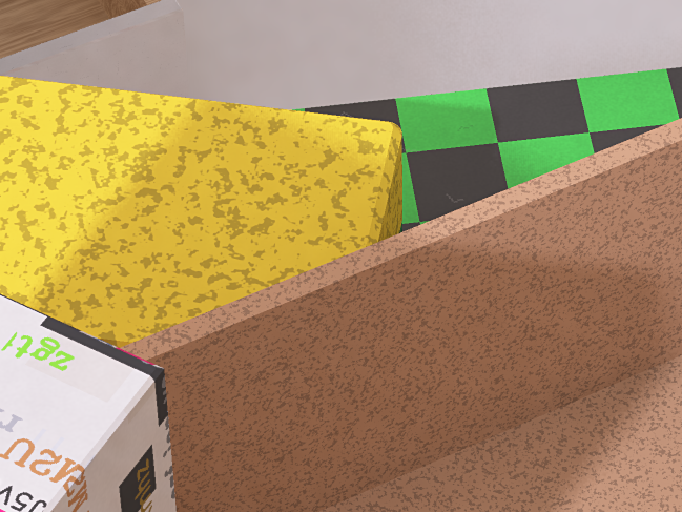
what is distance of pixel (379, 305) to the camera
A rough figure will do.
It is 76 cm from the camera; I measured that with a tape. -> 76 cm
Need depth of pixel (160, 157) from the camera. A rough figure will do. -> 82 cm
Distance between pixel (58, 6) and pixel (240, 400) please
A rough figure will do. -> 133 cm
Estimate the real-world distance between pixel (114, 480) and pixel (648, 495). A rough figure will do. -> 22 cm
